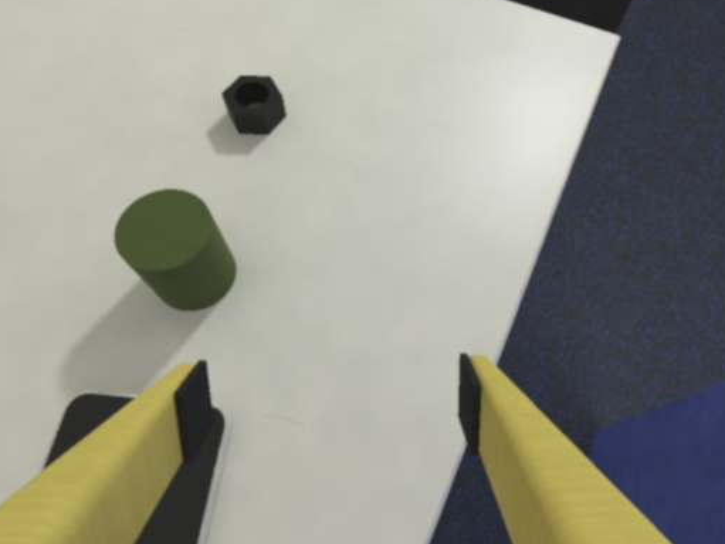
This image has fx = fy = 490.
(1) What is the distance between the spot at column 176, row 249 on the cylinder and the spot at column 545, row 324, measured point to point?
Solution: The 3D distance between the spot at column 176, row 249 on the cylinder and the spot at column 545, row 324 comes to 109.9 centimeters.
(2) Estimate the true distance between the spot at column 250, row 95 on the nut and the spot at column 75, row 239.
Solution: The straight-line distance between the spot at column 250, row 95 on the nut and the spot at column 75, row 239 is 13.2 centimeters.
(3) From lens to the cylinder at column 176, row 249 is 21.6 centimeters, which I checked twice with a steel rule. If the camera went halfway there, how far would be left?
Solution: That comes to 10.8 centimeters.
